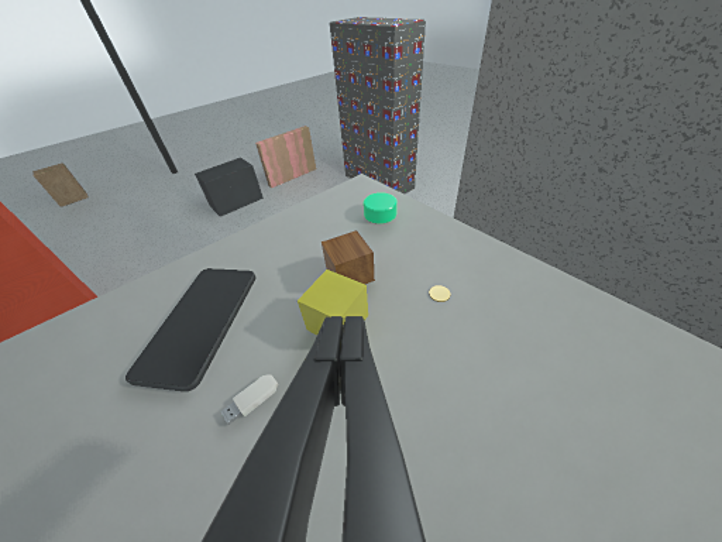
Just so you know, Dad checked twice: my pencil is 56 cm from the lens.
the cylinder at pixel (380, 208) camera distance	41 cm
